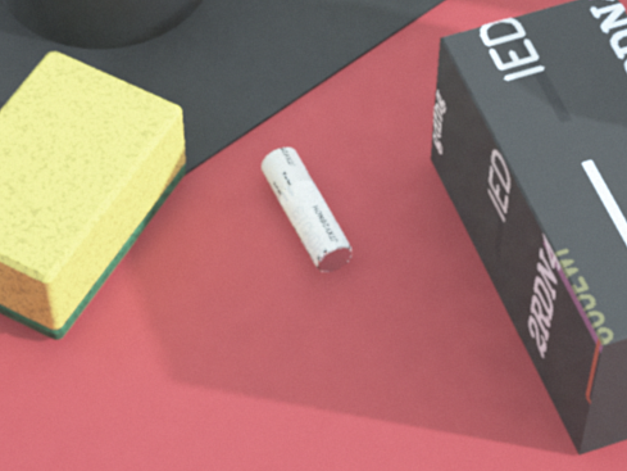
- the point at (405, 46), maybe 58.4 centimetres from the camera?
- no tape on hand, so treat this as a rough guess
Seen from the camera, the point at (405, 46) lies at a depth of 81.7 centimetres.
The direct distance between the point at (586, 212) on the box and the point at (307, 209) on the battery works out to 11.6 centimetres.
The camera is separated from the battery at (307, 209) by 75.3 centimetres.
